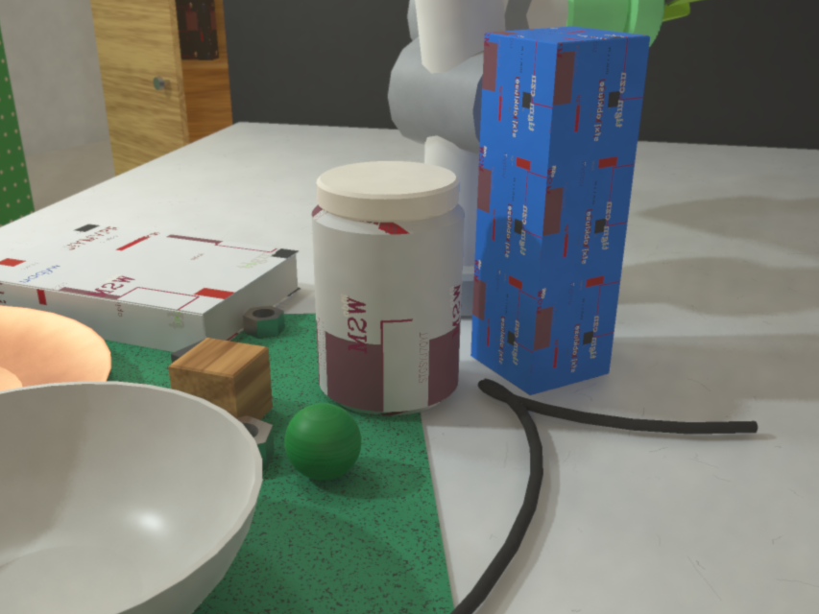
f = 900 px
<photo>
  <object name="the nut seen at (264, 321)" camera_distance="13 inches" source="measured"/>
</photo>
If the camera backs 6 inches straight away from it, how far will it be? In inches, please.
19 inches
